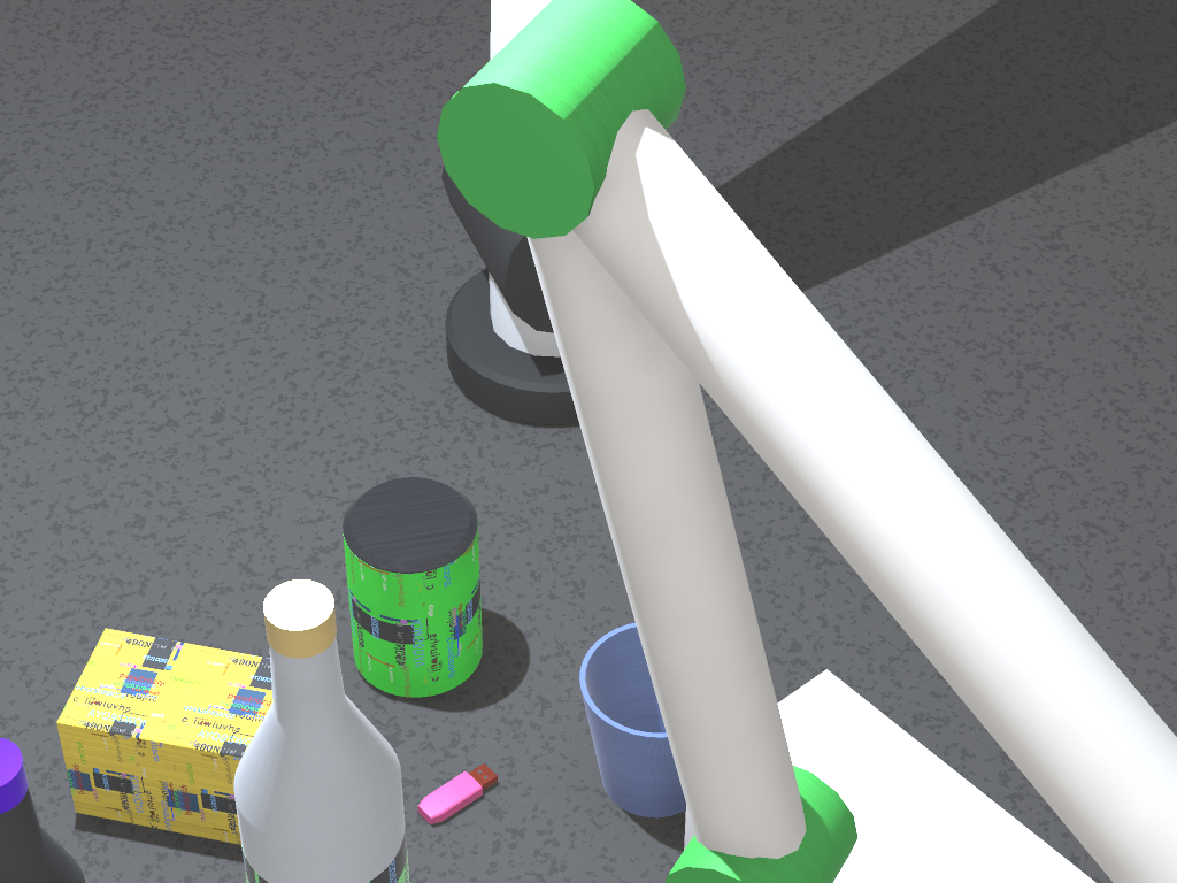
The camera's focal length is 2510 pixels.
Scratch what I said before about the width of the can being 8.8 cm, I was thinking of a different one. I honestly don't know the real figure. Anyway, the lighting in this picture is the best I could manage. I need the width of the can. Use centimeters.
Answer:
7.2 cm
